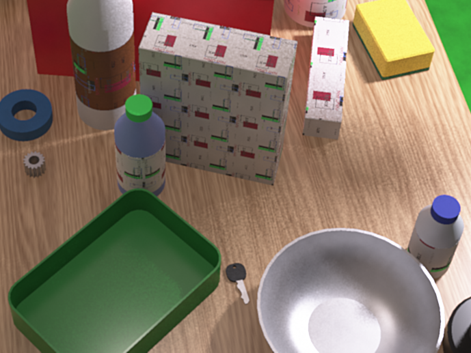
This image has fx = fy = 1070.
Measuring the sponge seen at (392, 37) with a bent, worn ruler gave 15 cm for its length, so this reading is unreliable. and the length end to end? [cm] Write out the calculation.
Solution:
Depth ≈ 141.6 cm
Opposite edges: (373, 1), (412, 73)
Size in the image = √((412 − 373)² + (73 − 1)²) = 82 px
True size = depth × size in the image / focal length = 141.6 × 82 / 1070 = 10.9 cm
